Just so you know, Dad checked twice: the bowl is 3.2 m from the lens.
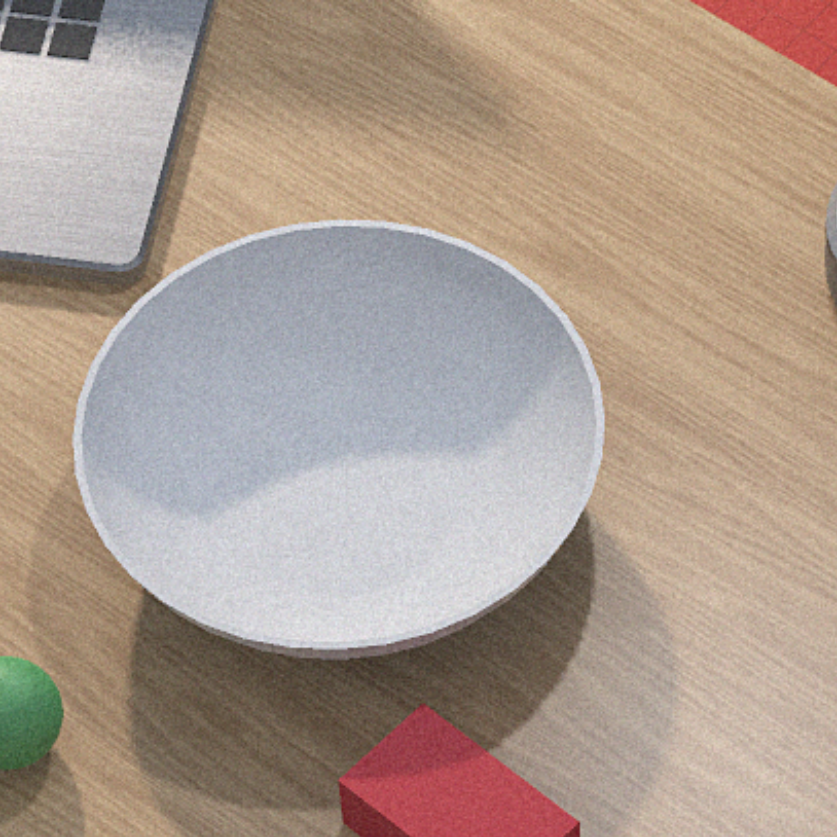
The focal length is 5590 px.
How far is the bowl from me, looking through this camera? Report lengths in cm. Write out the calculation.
Distance from the camera: about 320.0 cm (your figure)
Answer: 320.0 cm
